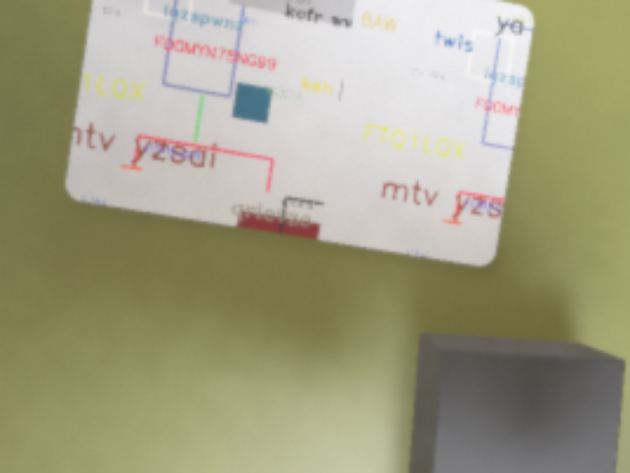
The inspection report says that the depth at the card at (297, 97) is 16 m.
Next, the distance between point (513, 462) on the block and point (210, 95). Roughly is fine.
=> 9 cm or so.
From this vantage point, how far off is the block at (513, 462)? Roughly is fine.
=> Looks like 14 cm.
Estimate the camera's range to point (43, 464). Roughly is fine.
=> The camera is 16 cm from point (43, 464).
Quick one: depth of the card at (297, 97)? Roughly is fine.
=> I think there's been a mix-up: it looks like 16 cm, not 16 m.
